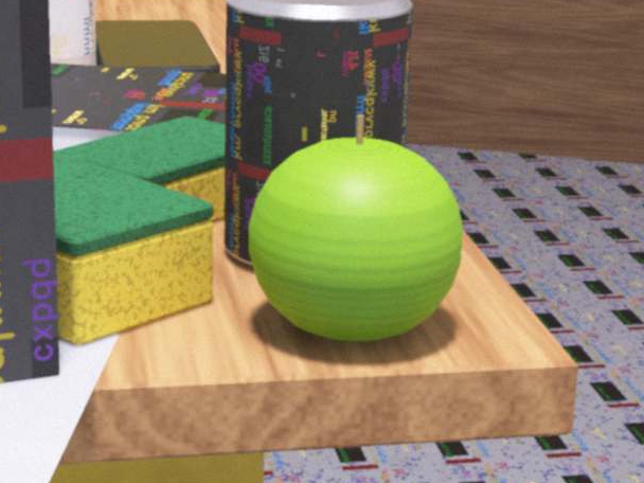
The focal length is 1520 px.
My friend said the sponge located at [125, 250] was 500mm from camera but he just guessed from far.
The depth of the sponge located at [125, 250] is 538mm.
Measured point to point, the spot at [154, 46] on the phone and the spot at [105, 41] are 34mm apart.
